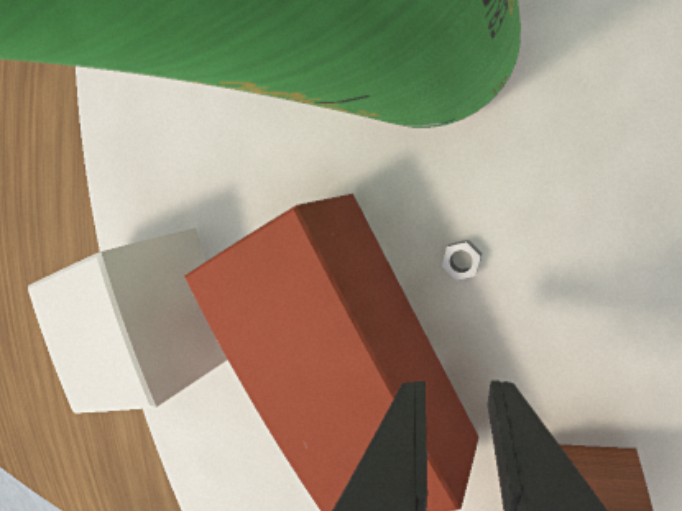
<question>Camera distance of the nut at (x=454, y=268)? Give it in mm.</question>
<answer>133 mm</answer>
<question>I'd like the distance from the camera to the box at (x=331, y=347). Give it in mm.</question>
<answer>112 mm</answer>
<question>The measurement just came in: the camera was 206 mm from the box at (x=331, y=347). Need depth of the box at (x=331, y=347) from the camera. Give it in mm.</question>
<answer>206 mm</answer>
